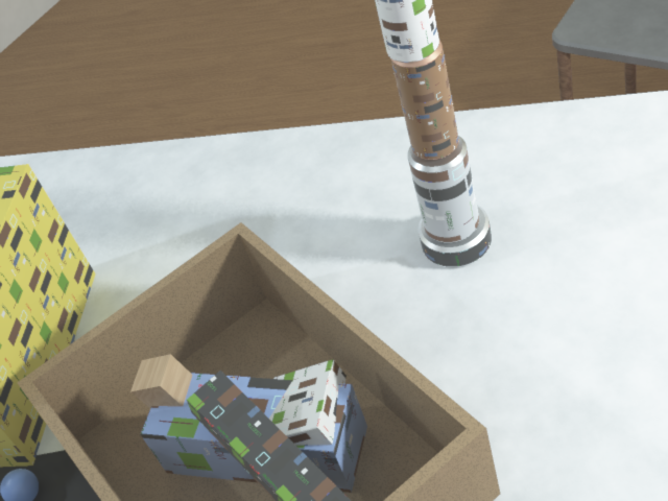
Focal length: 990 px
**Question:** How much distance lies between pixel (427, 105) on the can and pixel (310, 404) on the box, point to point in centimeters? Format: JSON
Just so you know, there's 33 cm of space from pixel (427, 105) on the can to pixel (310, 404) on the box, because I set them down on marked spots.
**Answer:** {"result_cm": 33}

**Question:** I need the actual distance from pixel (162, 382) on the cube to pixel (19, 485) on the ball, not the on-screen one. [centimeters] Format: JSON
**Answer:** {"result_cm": 21.1}

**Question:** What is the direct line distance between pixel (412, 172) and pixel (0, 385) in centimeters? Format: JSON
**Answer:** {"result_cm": 51.1}

